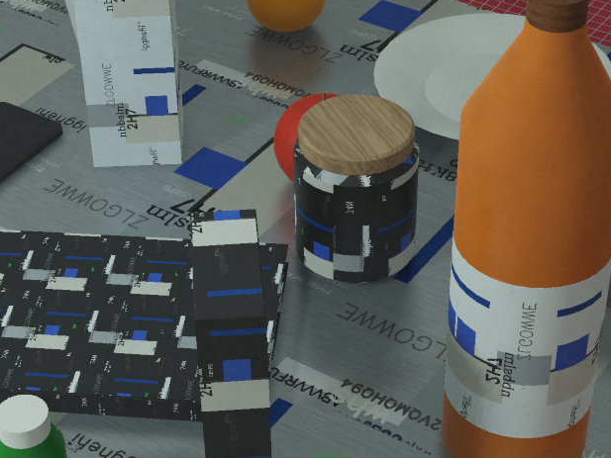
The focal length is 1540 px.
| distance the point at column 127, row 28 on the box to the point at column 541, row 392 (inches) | 16.6 |
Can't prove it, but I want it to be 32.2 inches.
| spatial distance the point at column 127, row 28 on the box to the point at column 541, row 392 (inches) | 16.6 |
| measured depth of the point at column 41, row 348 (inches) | 39.2 |
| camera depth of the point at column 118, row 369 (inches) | 38.6 |
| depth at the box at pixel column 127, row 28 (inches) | 43.5 |
